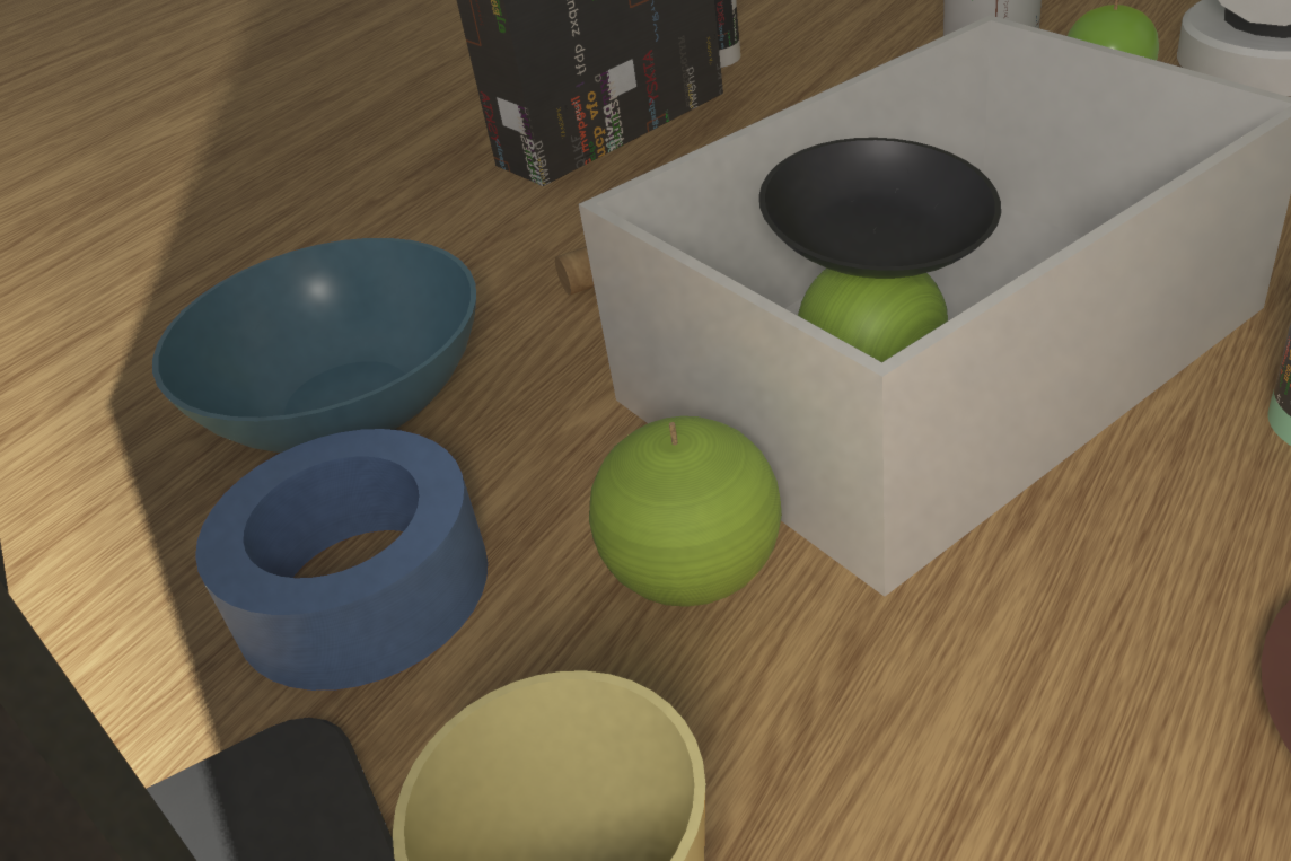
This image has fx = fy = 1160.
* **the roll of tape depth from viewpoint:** 46.5 centimeters
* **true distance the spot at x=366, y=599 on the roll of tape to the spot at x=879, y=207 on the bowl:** 31.3 centimeters
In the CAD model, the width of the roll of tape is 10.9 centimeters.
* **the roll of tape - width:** 10.9 centimeters
